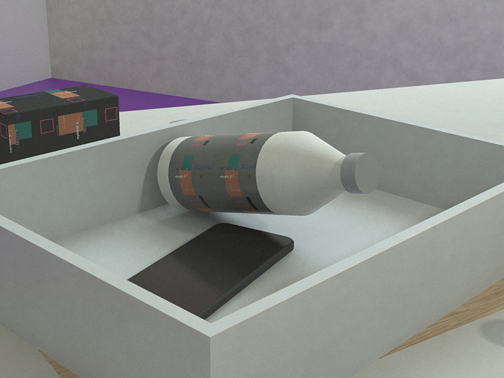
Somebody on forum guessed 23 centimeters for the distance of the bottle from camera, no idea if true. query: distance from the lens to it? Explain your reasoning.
True size ≈ 6.4 cm
Edges: (268, 132), (268, 214)
Apparent size = 214 − 132 = 82 px
Focal length ≈ 810 px
Distance = focal length × true size / apparent size = 810 × 6.4 / 82 = 63.2 cm
